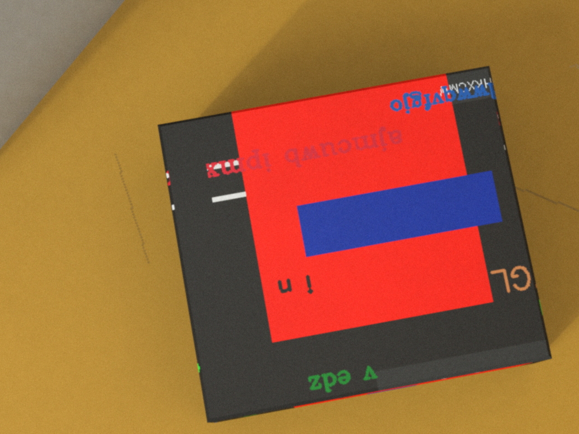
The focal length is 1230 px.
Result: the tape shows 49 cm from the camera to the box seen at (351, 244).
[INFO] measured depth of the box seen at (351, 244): 49 cm
